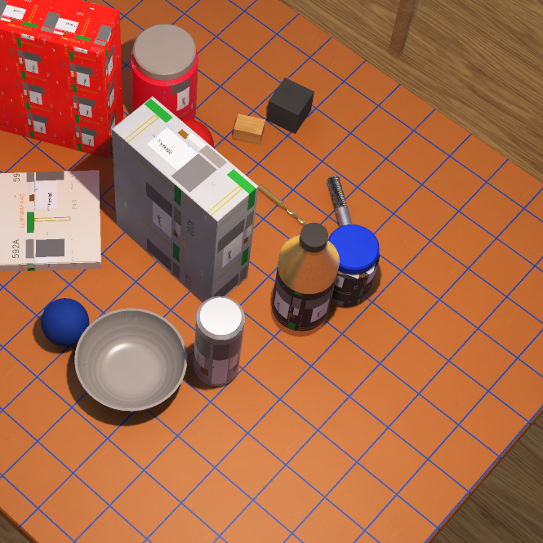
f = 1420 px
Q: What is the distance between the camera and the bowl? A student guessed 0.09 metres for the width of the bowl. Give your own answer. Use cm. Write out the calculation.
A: Real size ≈ 12.5 cm
Opposite edges: (92, 397), (168, 321)
Size in the image = √((168 - 92)² + (397 - 321)²) = 107 px
Distance = focal length · real size / size in the image = 1420 · 12.5 / 107 = 165.9 cm
